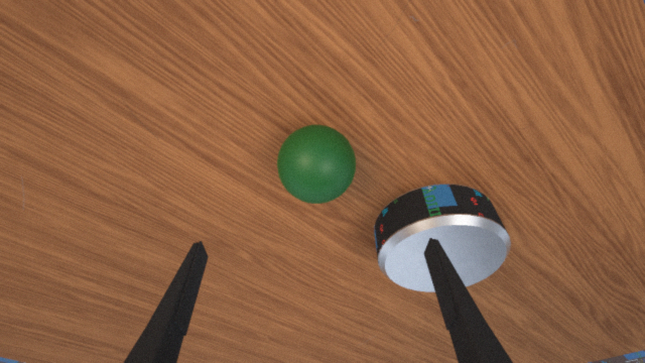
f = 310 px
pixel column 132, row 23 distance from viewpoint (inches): 5.7
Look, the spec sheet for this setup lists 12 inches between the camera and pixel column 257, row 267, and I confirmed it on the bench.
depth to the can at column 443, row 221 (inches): 7.8
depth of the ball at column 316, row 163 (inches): 6.4
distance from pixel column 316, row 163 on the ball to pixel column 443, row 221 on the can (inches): 3.7
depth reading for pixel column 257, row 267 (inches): 12
